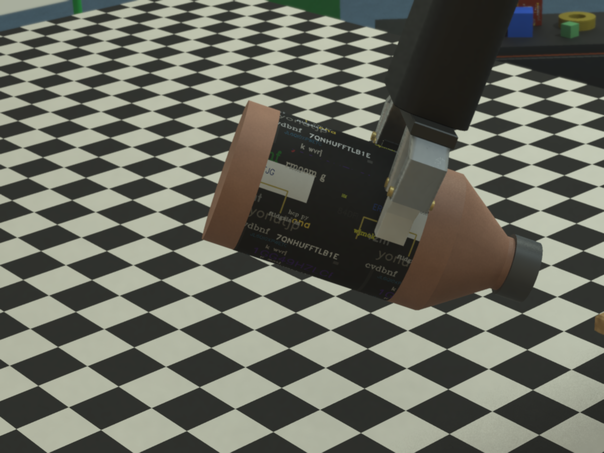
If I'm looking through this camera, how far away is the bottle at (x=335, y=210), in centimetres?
61.4 centimetres
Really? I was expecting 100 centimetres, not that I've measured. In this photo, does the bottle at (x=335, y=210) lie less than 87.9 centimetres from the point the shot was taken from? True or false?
True
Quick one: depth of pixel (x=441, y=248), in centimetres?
62 centimetres
